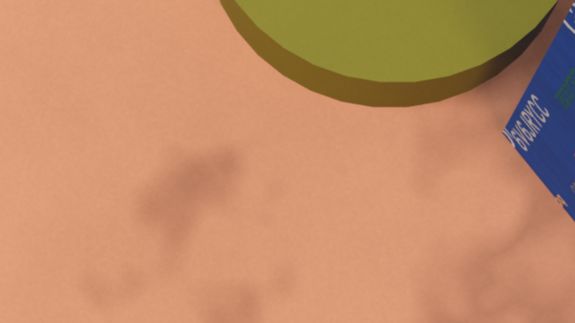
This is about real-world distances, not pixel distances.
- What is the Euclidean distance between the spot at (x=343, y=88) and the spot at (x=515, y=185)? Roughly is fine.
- 4 centimeters
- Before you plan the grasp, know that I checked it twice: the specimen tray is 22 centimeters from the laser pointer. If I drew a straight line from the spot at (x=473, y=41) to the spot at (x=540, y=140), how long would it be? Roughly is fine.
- 2 centimeters
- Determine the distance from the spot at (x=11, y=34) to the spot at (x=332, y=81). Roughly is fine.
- 6 centimeters
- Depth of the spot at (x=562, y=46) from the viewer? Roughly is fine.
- 29 centimeters
